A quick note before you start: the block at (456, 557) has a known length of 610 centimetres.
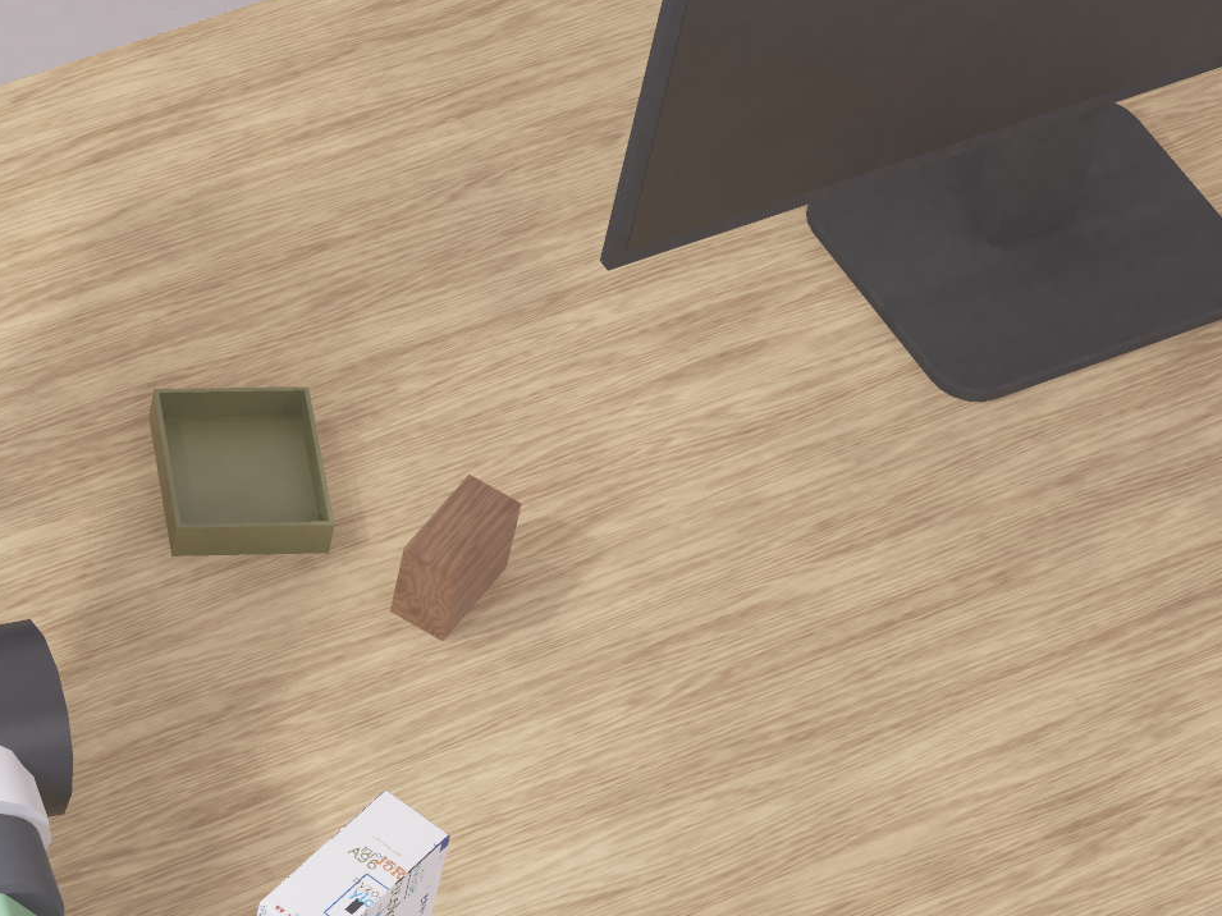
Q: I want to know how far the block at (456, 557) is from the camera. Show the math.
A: 610 centimetres can't be right, so I'll go by the picture.
Real size: about 8.3 cm
Edge pixels: (402, 619), (507, 497)
Size in the image = sqrt((507 - 402)^2 + (619 - 497)^2) = 161 px
Focal length: about 6250 px
Depth = focal length * real size / size in the image = 6250 * 8.3 / 161 = 322.2 cm
